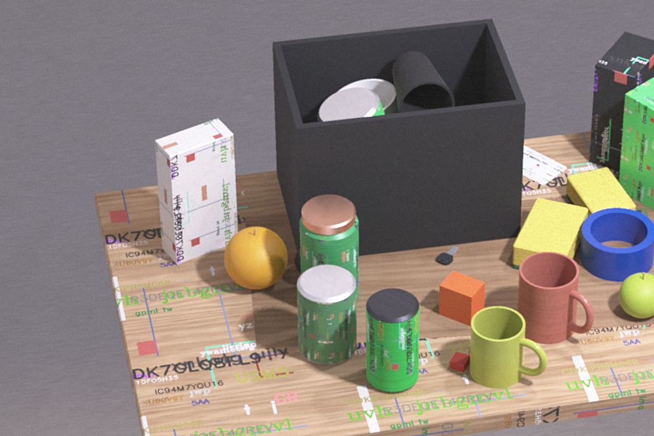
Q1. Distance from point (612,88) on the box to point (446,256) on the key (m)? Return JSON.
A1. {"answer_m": 0.33}

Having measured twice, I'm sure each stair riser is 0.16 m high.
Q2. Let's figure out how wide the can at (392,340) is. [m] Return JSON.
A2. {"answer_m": 0.07}

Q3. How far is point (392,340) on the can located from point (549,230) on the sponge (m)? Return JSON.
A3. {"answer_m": 0.35}

